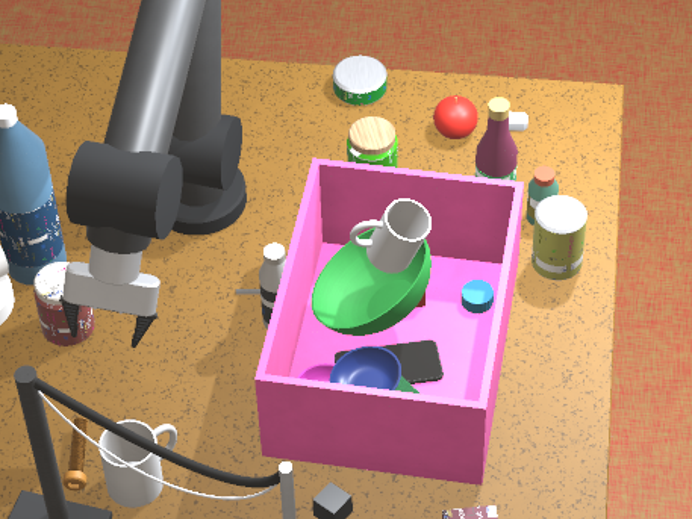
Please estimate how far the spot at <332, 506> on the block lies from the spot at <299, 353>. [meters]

0.29

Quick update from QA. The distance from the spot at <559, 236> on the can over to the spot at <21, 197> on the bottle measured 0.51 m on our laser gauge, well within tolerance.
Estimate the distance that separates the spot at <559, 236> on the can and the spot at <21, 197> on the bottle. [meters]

0.51

